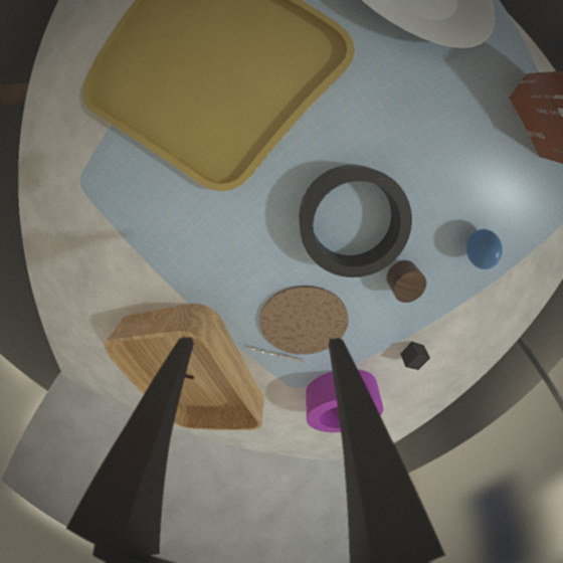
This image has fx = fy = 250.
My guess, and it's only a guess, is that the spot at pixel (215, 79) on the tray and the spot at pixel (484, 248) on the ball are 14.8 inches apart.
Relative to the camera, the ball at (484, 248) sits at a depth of 7.3 inches.
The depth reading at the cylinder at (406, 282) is 8.7 inches.
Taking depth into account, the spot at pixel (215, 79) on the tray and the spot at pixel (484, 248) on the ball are 11.2 inches apart.
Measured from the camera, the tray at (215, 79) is 6 inches away.
